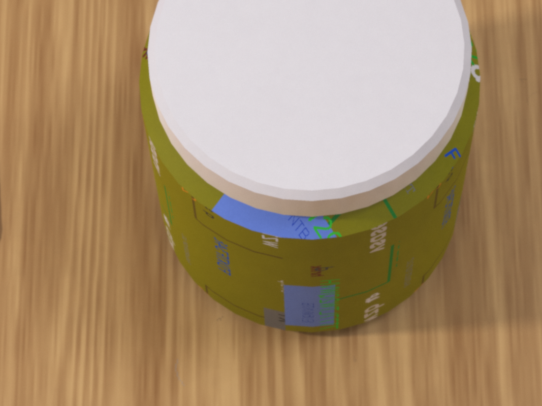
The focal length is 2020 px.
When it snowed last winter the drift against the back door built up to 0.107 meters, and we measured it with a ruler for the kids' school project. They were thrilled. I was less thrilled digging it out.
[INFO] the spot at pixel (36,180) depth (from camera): 0.613 meters
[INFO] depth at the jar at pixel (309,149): 0.502 meters
